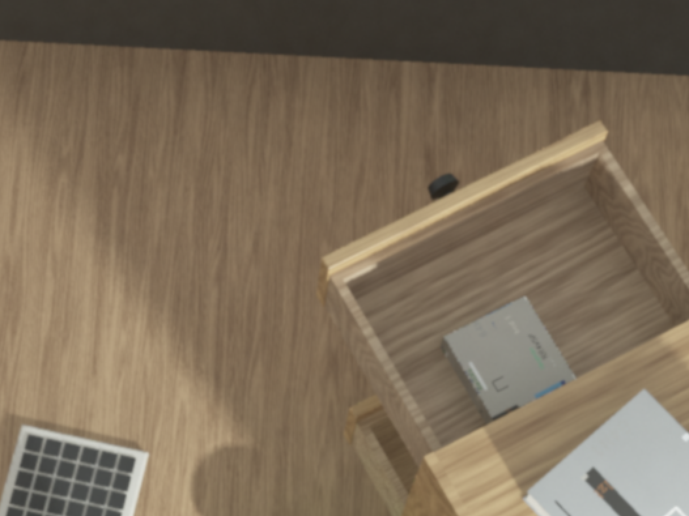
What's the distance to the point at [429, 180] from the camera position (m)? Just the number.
1.94
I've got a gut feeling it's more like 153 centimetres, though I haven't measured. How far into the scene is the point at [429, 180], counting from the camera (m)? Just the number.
1.94
